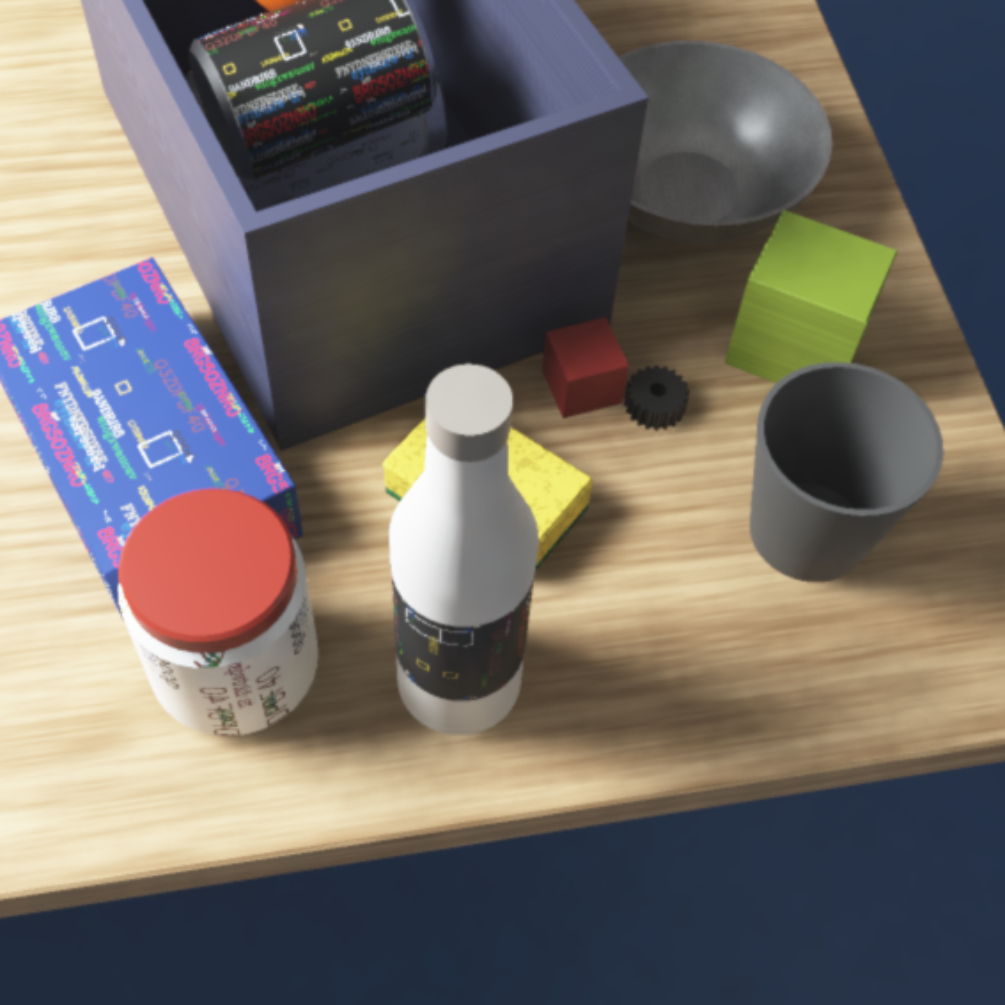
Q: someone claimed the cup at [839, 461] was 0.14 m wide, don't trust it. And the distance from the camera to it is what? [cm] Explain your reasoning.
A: Real size ≈ 10.5 cm
Opposite edges: (753, 540), (902, 384)
Apparent size = √((902 − 753)² + (540 − 384)²) = 216 px
Focal length ≈ 1420 px
Distance = focal length × real size ÷ apparent size = 1420 × 10.5 ÷ 216 = 69.0 cm
